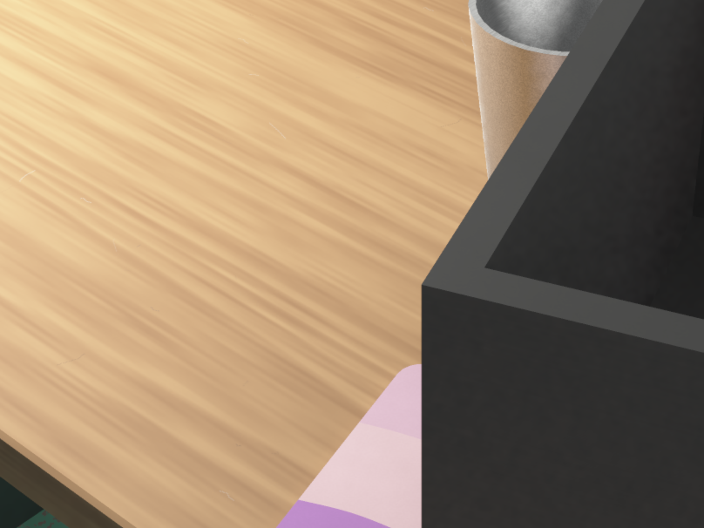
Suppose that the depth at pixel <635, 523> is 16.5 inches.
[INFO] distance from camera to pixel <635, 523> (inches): 16.5
